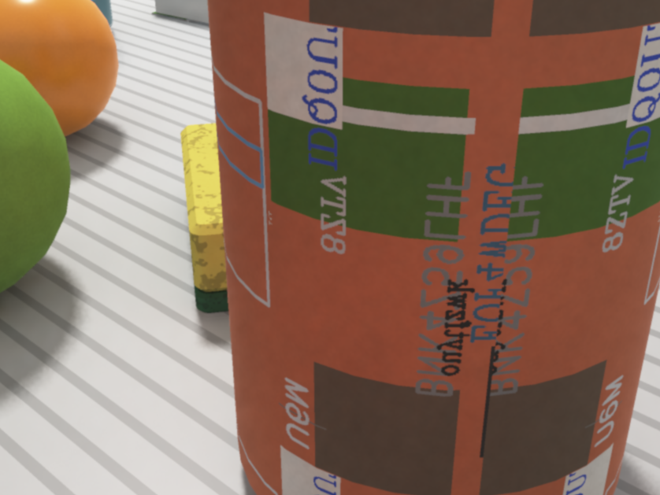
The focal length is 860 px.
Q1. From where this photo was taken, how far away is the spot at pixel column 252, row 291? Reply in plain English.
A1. The z-distance from the camera to the spot at pixel column 252, row 291 is 13.7 centimeters.

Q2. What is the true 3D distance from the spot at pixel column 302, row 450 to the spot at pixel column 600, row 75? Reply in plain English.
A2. The distance from the spot at pixel column 302, row 450 to the spot at pixel column 600, row 75 is 7.6 centimeters.

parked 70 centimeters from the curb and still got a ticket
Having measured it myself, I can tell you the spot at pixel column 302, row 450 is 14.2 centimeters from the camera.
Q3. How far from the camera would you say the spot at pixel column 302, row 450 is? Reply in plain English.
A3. The spot at pixel column 302, row 450 has a depth from the camera of 14.2 centimeters.

